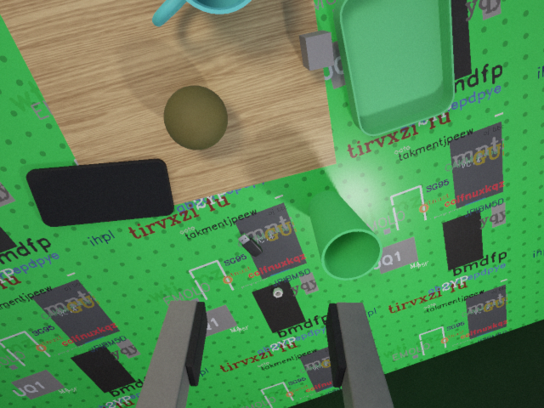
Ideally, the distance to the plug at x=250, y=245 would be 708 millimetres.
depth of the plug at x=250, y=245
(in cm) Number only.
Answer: 51.7
